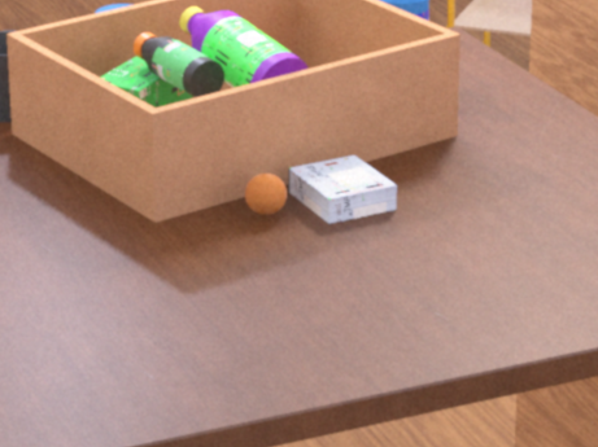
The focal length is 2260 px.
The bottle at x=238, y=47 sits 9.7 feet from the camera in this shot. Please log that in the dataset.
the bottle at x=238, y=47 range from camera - 9.7 feet
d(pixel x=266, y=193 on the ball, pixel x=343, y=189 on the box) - 0.3 feet
